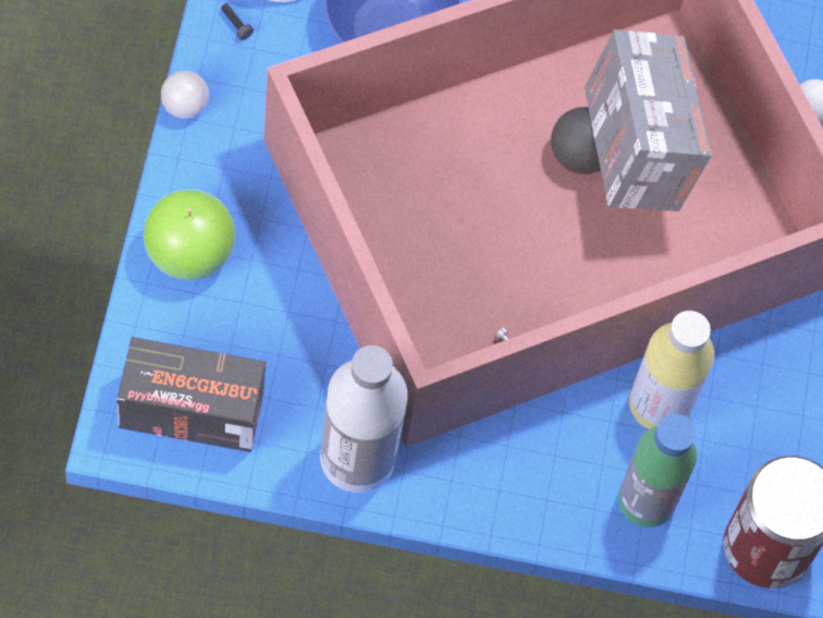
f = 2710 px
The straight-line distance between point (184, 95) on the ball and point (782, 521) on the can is 0.61 m.
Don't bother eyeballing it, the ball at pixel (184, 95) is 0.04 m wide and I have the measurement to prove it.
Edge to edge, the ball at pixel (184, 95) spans 0.04 m.
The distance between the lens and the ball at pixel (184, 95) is 2.33 m.
